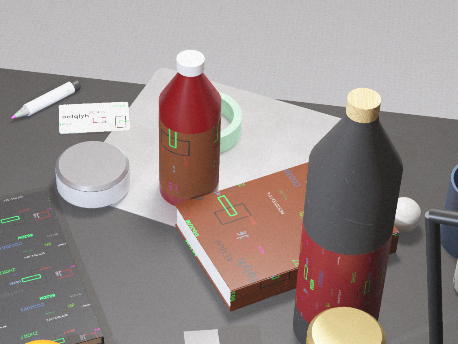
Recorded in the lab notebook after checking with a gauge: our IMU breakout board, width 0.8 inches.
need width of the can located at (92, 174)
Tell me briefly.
Probably around 3.3 inches.
